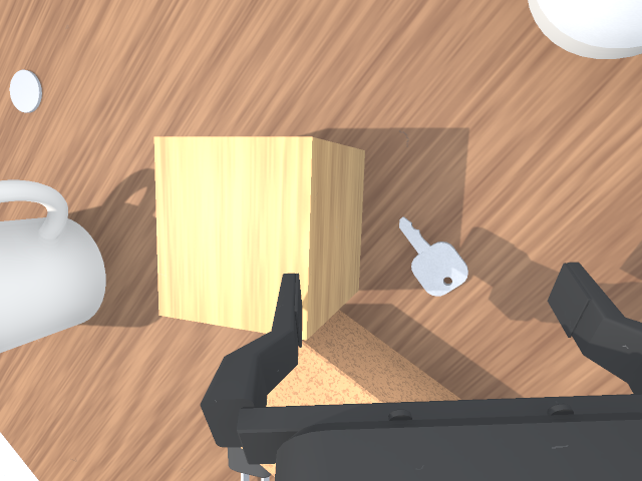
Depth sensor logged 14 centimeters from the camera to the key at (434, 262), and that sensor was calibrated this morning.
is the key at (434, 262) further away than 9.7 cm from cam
yep

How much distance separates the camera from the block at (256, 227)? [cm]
10.6

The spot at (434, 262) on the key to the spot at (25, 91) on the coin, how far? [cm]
19.1

